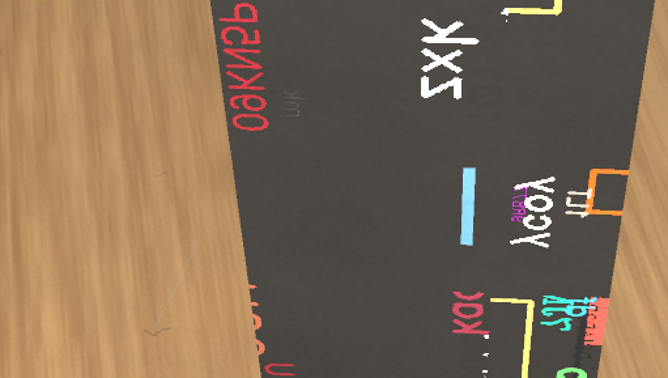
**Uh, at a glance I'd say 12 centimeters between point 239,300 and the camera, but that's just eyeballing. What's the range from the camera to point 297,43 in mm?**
Somewhere near 199 millimetres.

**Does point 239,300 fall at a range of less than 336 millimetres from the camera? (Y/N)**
N

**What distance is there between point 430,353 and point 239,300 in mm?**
About 241 millimetres, straight-line.

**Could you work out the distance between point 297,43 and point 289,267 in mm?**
46 millimetres or so.

